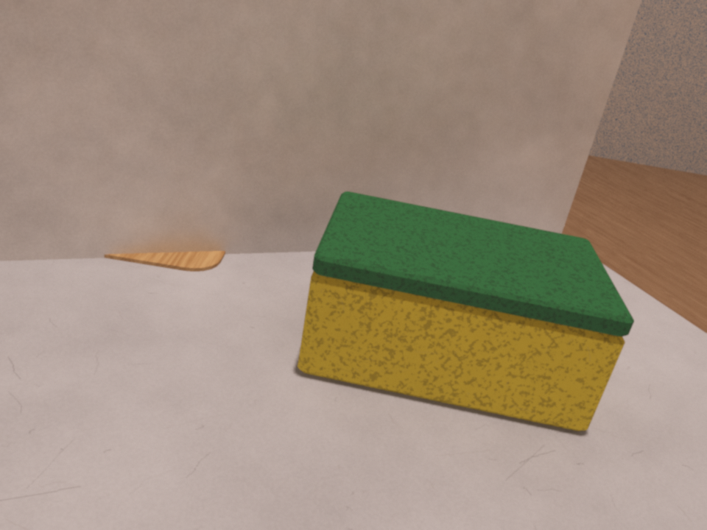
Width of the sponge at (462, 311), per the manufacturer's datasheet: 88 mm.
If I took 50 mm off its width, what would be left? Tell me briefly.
That would be 38 mm.
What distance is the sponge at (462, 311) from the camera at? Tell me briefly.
The camera sees the sponge at (462, 311) at a depth of 170 mm.
